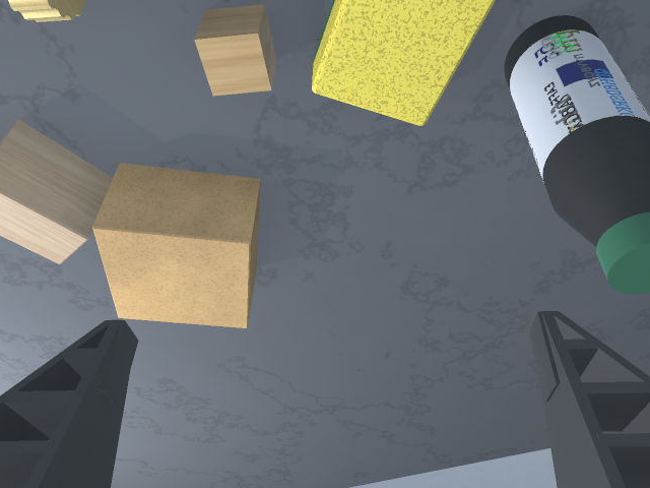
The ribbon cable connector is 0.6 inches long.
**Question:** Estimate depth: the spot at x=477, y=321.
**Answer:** 18 inches

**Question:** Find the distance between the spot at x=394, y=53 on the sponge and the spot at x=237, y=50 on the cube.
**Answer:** 2.8 inches

